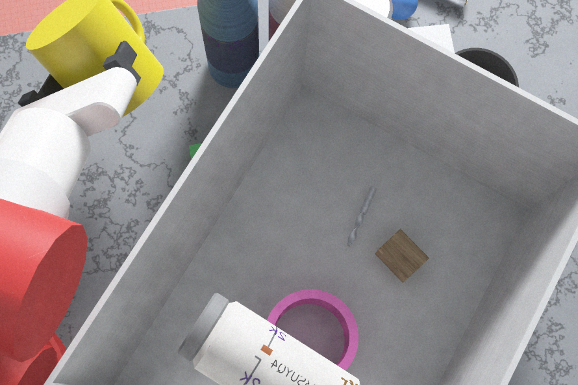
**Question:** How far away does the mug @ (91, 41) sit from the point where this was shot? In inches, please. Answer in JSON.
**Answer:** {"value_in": 25.2}

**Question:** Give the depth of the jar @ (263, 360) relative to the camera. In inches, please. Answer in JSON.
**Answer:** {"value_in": 23.3}

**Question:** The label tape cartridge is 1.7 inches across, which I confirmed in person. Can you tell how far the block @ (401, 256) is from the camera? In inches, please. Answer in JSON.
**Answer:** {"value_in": 30.2}

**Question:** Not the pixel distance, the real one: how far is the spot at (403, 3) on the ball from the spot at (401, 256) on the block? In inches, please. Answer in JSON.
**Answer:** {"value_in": 11.6}

